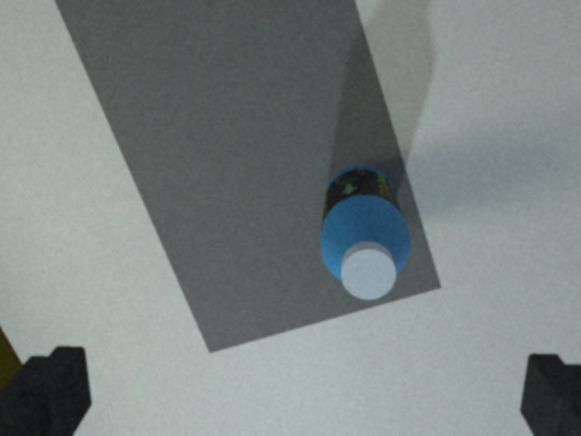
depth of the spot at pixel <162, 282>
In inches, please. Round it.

20 inches

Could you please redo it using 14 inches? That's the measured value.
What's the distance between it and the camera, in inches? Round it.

14 inches

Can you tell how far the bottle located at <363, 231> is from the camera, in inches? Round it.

9 inches

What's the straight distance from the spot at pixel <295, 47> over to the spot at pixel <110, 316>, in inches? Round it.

8 inches

